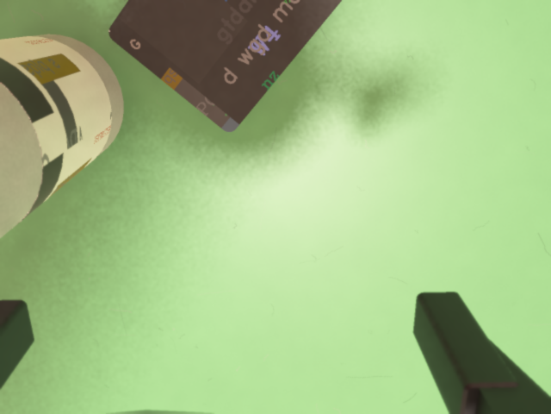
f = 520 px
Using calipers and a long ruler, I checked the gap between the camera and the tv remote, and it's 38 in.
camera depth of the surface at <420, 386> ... 9 in
